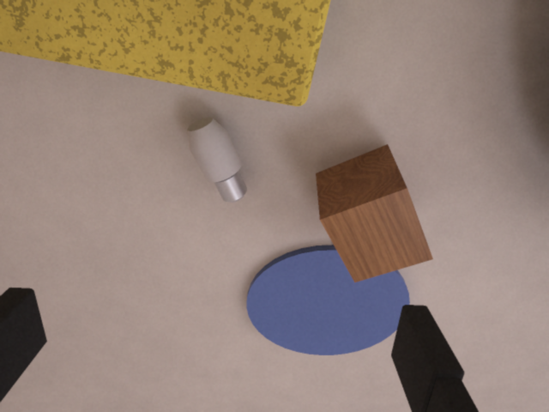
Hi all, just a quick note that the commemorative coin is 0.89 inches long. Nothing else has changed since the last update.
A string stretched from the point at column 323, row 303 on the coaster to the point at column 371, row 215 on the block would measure 3.6 inches.
